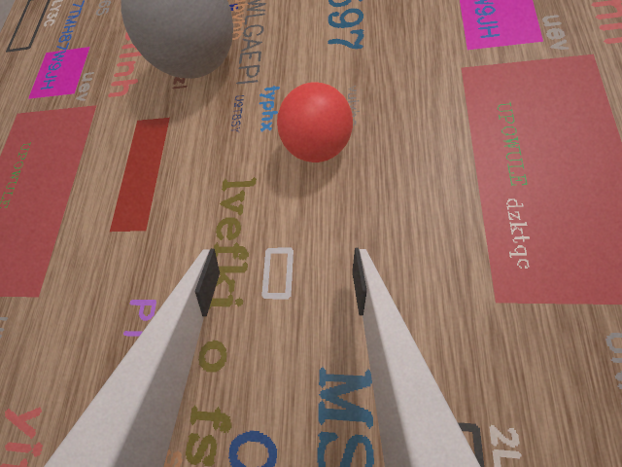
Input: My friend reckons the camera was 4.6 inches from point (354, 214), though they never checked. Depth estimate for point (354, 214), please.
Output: 6.8 inches
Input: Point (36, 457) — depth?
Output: 6.3 inches
